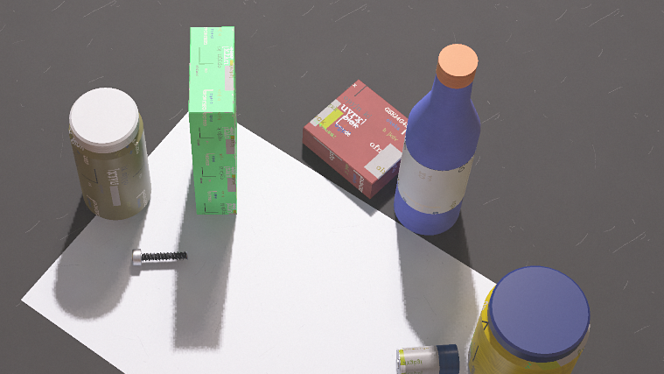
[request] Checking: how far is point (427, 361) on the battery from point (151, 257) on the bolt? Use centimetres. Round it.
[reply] 26
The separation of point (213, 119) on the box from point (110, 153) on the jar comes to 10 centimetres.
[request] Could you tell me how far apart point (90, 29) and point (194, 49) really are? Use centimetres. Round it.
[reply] 25
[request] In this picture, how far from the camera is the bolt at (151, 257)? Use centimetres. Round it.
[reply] 126
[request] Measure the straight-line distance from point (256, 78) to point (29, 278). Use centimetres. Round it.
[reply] 30
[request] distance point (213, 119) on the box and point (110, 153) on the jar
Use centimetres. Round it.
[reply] 10
